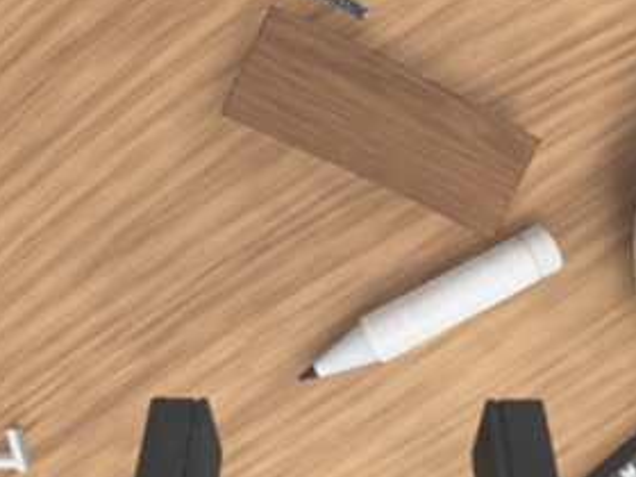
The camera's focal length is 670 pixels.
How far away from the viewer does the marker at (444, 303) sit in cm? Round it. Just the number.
23

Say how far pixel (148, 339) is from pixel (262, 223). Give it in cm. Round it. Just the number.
6

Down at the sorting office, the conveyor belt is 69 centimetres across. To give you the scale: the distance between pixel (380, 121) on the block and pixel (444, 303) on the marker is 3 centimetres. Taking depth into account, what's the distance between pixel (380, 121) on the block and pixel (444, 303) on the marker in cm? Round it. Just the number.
3

